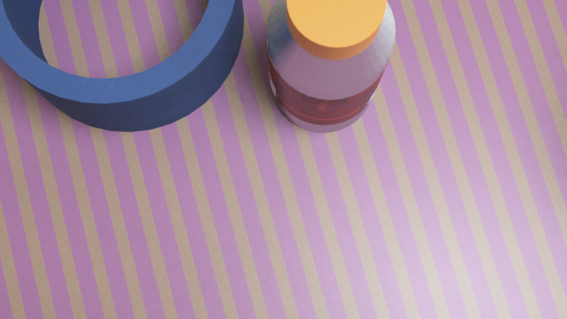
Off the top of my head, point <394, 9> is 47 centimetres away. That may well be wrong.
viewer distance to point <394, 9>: 35 centimetres
